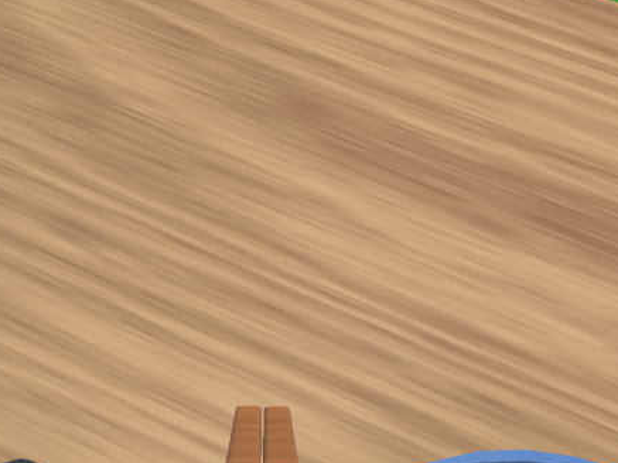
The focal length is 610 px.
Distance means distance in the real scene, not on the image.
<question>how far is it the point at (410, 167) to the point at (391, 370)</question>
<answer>3.2 in</answer>
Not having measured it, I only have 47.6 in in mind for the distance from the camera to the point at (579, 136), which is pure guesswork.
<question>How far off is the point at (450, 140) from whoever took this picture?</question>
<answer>10 in</answer>
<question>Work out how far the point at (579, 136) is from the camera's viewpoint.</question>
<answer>10.2 in</answer>
